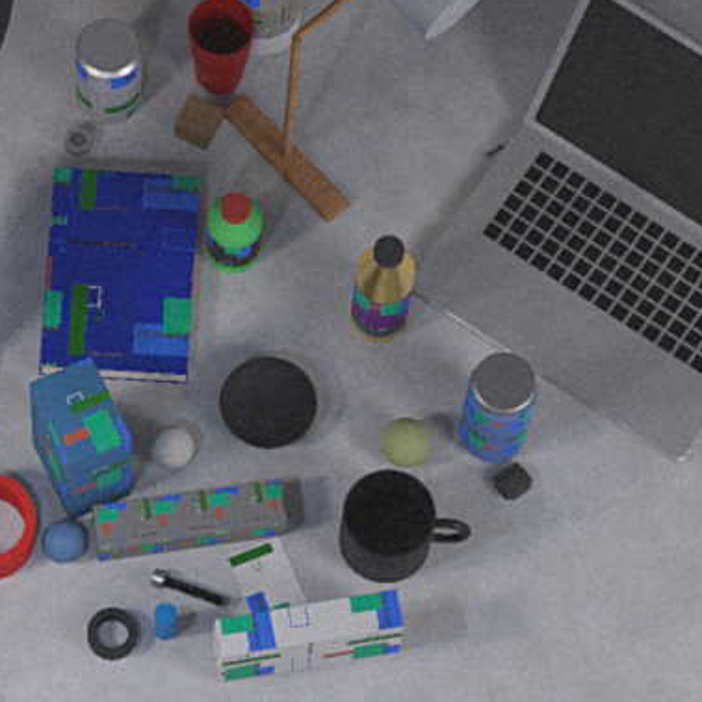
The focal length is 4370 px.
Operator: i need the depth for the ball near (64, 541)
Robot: 13.9 feet
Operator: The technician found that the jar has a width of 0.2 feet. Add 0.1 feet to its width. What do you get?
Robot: 0.3 feet
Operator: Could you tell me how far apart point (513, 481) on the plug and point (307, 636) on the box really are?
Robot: 0.9 feet
